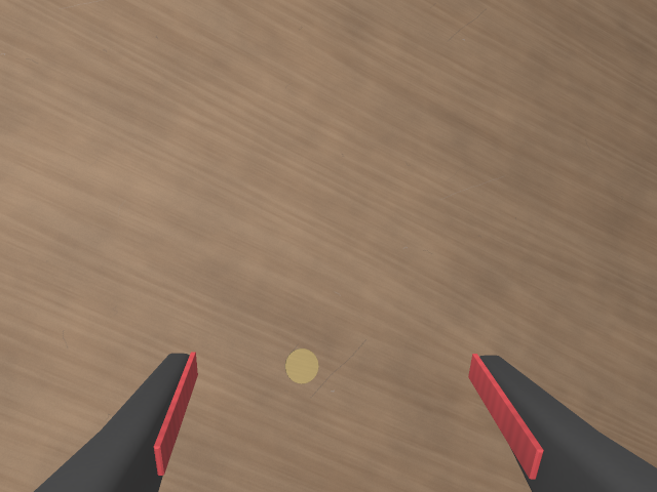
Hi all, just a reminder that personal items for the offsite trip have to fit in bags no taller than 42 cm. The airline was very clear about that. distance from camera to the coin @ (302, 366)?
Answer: I'd estimate 29.5 cm.
